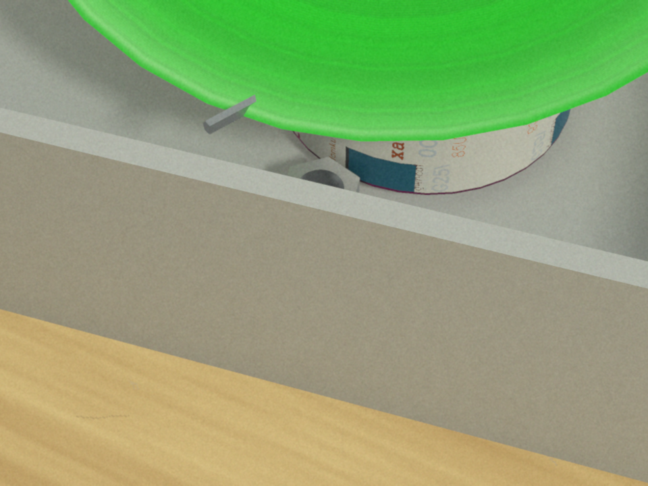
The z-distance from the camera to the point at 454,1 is 0.376 meters.
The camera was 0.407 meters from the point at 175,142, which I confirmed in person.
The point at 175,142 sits 0.407 meters from the camera.
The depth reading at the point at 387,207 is 0.301 meters.
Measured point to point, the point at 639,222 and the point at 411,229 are 0.114 meters apart.
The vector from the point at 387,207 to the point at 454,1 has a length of 0.096 meters.
